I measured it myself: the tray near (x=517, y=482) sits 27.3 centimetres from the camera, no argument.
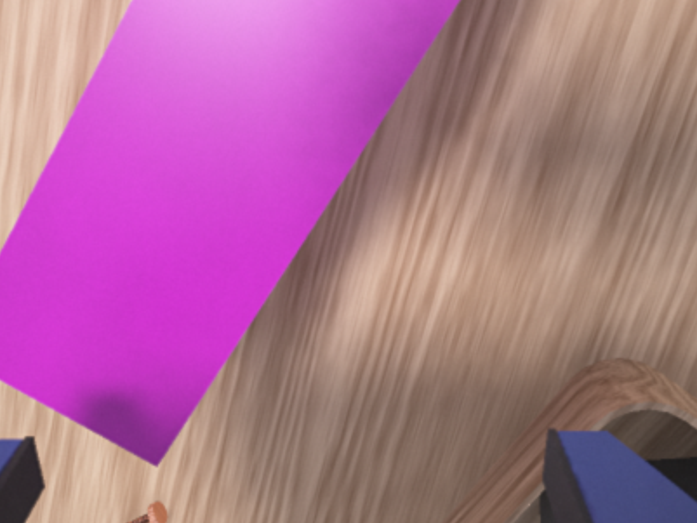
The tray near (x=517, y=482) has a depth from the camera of 27.3 centimetres.
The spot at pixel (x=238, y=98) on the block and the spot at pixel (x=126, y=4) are 11.3 centimetres apart.
